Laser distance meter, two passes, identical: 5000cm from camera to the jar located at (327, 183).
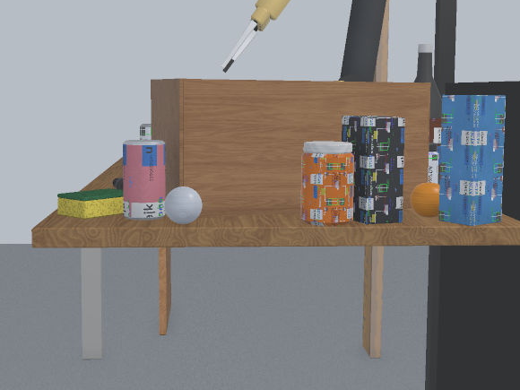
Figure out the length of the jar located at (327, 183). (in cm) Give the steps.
5000cm can't be right, so I'll go by the picture.
Distance ≈ 127.0 cm
Opposite edges: (326, 225), (328, 142)
Span in the image = √((328 − 326)² + (225 − 142)²) = 83 px
Focal length ≈ 850 px
True span = distance × span in the image / focal length = 127.0 × 83 / 850 = 12.4 cm
